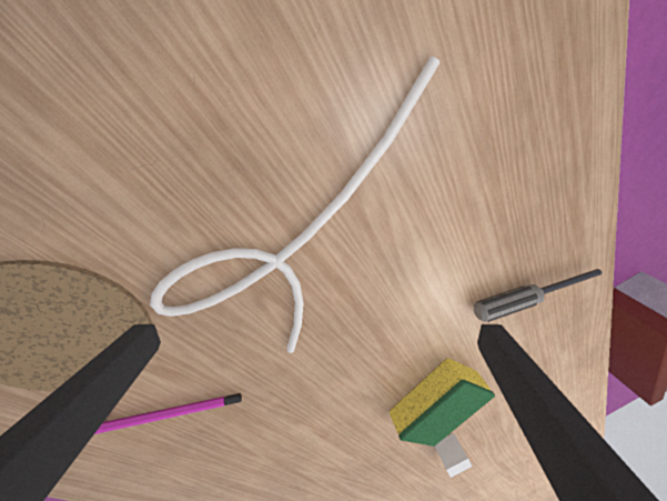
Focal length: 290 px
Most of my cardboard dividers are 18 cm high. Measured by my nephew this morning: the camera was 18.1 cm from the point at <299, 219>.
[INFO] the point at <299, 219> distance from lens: 18.1 cm
